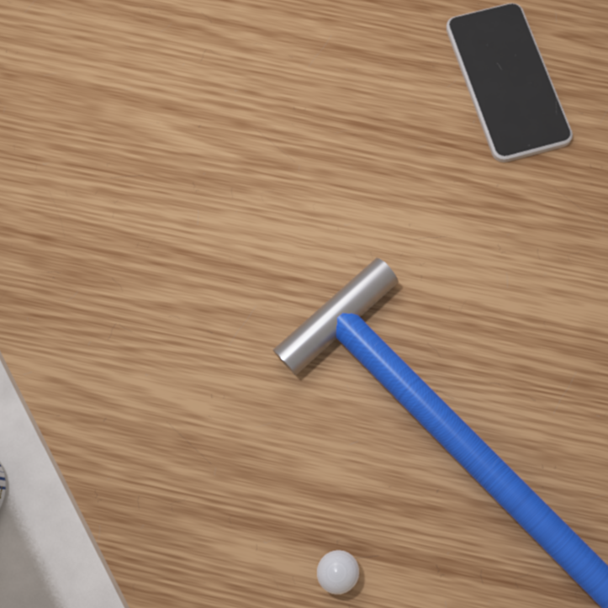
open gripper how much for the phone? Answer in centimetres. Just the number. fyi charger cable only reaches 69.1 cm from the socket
7.2
